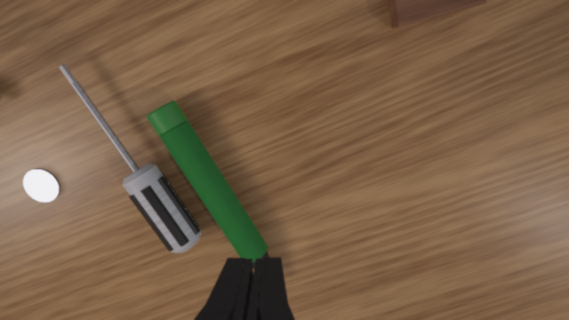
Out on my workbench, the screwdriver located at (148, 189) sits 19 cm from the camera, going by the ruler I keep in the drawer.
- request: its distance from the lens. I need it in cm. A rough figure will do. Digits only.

19

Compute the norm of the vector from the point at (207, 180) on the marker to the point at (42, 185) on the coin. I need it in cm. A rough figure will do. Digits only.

11

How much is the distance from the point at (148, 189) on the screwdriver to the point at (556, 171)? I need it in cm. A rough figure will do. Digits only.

24

